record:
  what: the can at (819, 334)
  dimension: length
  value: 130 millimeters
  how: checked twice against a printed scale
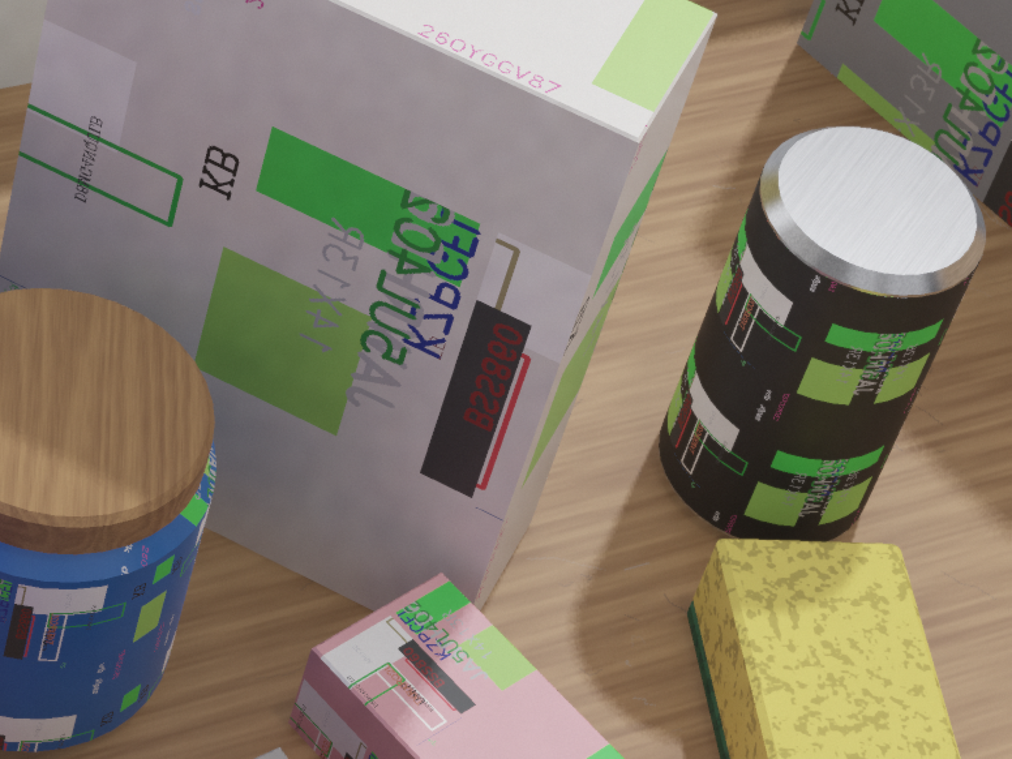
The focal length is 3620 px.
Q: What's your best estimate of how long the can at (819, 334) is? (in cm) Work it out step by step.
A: Physical size ≈ 13.0 cm, as given
Answer: 13.0 cm
